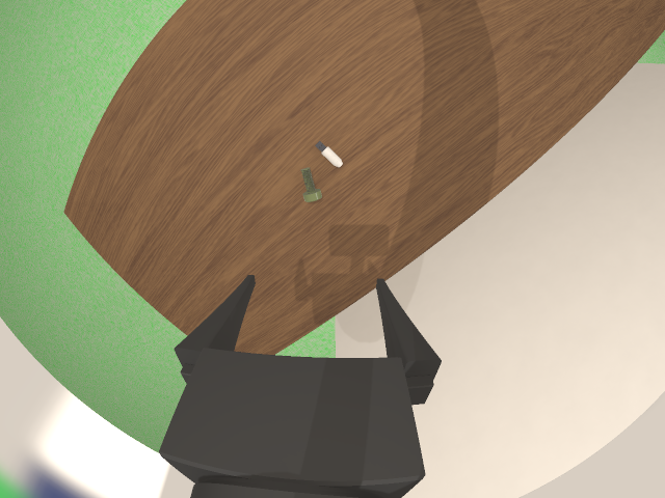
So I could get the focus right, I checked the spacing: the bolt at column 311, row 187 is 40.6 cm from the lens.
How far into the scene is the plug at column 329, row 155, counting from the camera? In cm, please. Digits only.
38.9
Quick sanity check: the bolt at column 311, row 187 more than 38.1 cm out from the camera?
Yes
